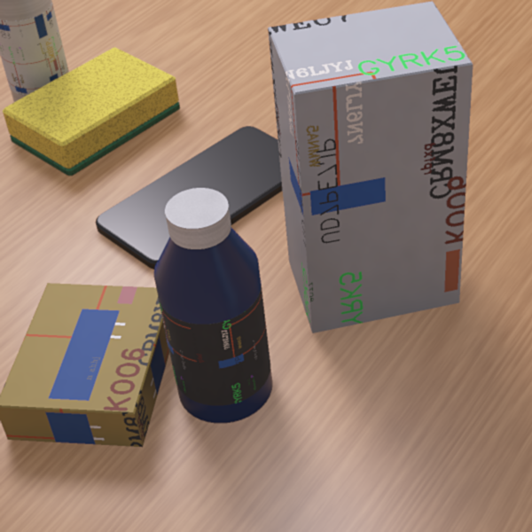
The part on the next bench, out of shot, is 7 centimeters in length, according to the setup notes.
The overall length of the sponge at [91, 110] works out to 11 centimeters.
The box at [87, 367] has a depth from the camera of 58 centimeters.
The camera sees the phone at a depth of 74 centimeters.
